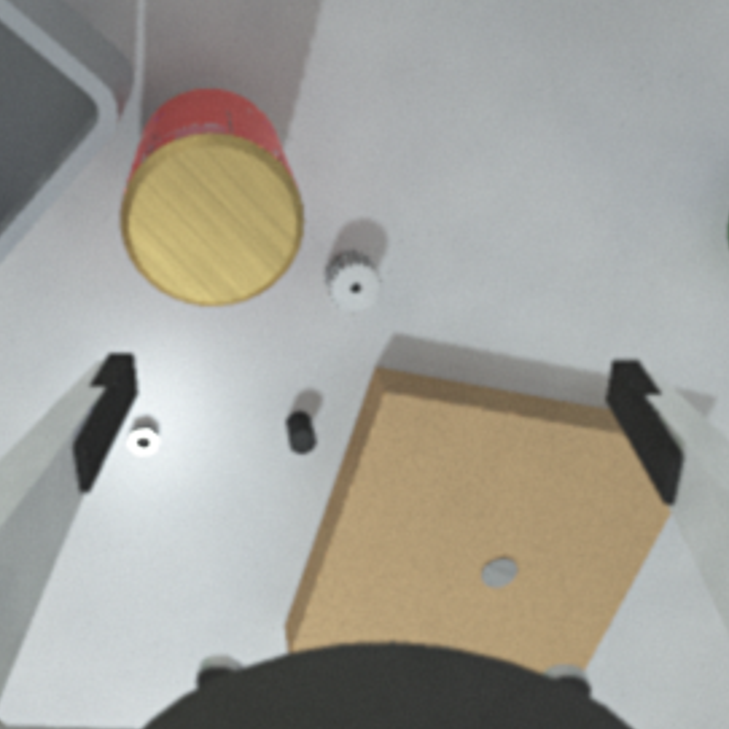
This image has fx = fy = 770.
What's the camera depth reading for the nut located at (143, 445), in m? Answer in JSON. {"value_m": 0.468}
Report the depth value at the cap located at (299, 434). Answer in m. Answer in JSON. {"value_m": 0.464}
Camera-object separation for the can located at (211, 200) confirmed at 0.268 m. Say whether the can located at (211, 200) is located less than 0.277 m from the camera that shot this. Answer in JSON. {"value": true}
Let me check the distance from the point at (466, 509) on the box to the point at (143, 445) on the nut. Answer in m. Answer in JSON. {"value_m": 0.189}
